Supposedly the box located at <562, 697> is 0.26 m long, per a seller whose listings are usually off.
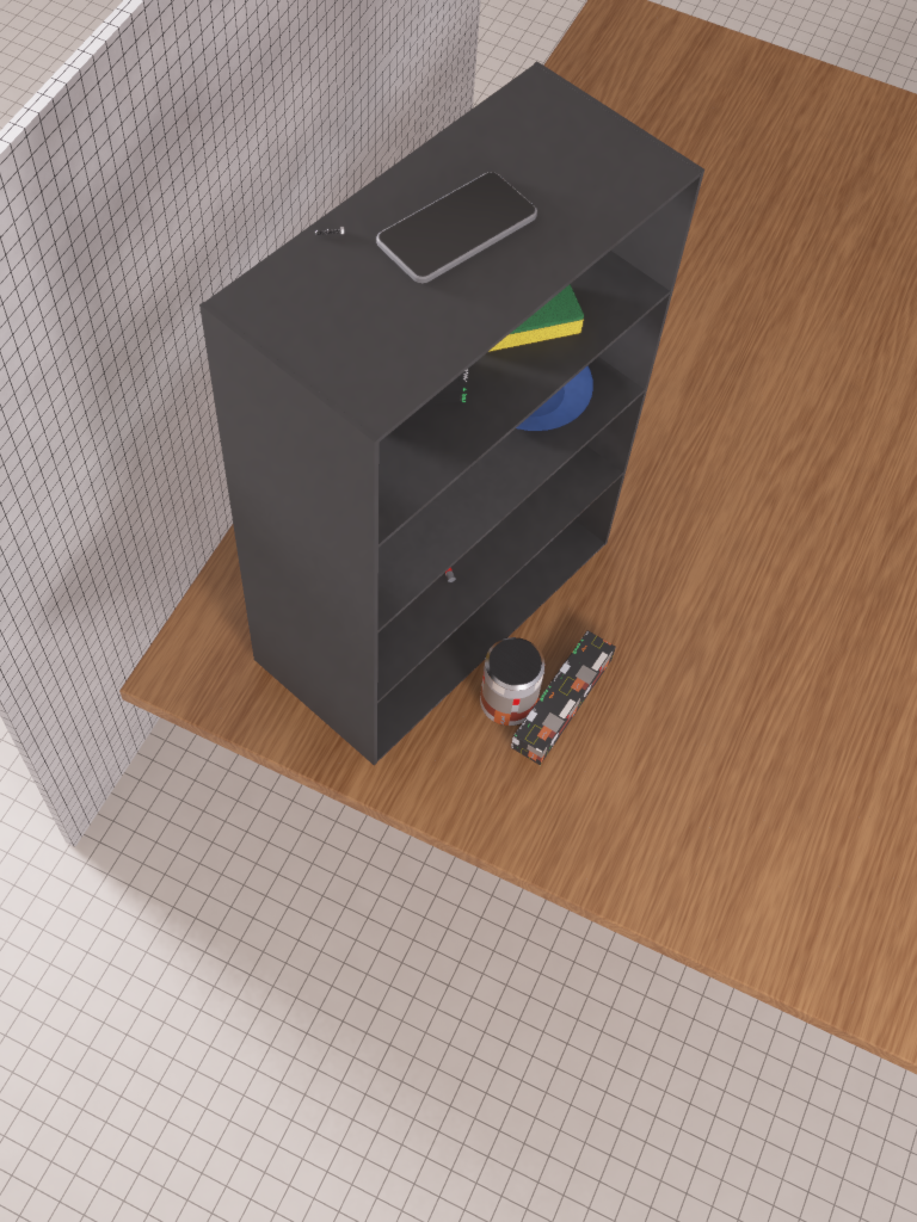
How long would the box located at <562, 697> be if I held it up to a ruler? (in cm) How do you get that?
Depth ~ 184.5 cm
Endpoints: (523, 754), (602, 639)
Apparent size = sqrt((602 - 523)**2 + (754 - 639)**2) = 140 px
Focal length ~ 1440 px
Physical size = depth * apparent size / focal length = 184.5 * 140 / 1440 = 17.9 cm
